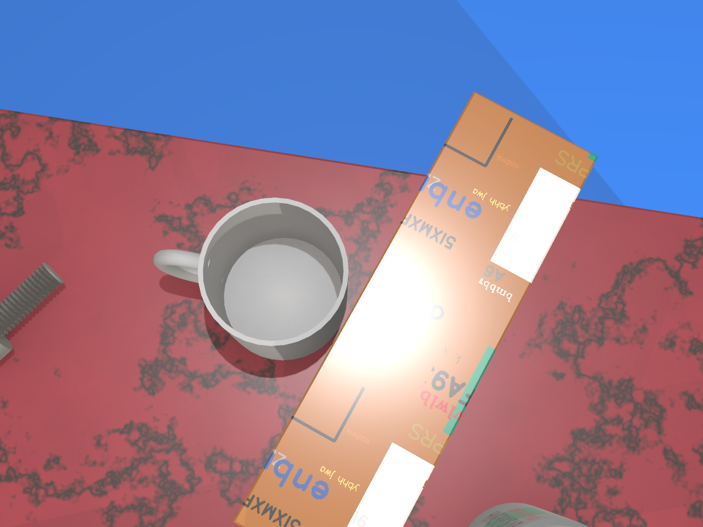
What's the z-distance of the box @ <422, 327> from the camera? 0.372m
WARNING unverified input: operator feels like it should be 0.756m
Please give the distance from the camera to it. 0.372m
